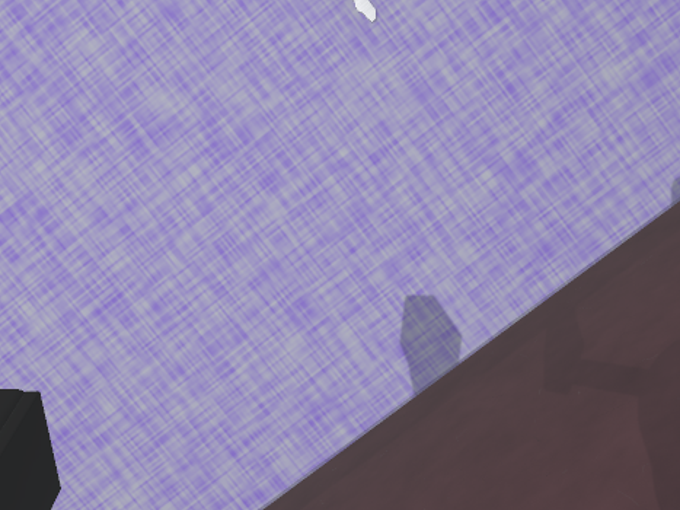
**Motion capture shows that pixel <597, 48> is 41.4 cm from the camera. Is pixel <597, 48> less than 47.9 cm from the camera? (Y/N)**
Y

